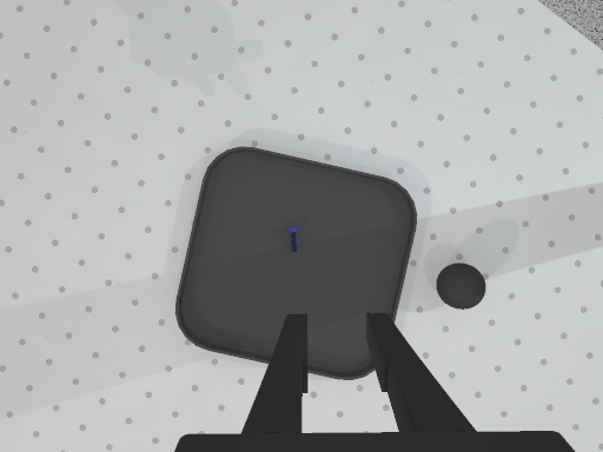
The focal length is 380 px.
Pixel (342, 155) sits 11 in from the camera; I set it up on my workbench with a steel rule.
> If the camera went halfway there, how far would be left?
5.5 in
